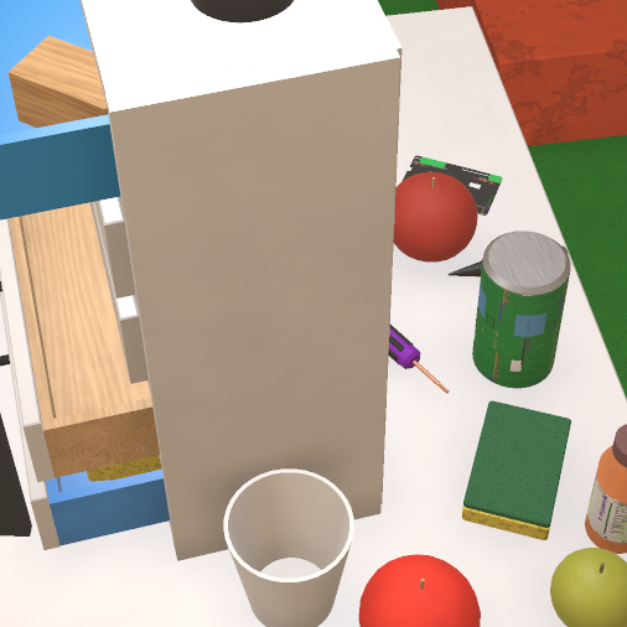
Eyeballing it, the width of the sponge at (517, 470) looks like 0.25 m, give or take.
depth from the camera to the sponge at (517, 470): 1.031 m
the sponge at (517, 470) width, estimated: 0.063 m
